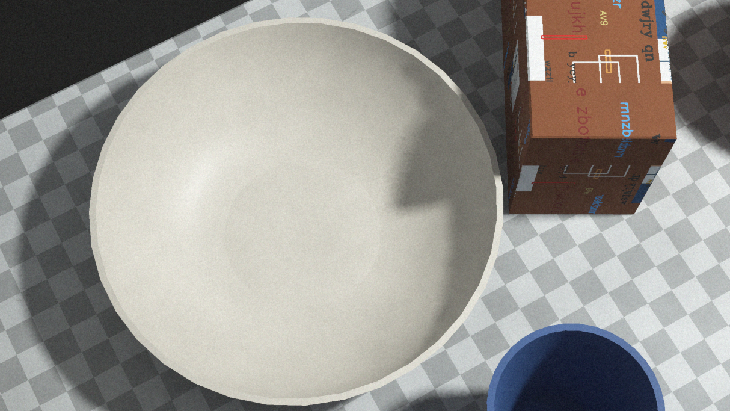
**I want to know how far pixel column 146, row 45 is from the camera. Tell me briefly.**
Estimated at 65.2 in.

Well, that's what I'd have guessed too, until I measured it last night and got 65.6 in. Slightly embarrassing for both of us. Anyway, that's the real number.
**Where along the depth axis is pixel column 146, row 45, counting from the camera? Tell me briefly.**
65.6 in from the camera.

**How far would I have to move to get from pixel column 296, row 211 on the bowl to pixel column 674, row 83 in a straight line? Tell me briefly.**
8.2 in

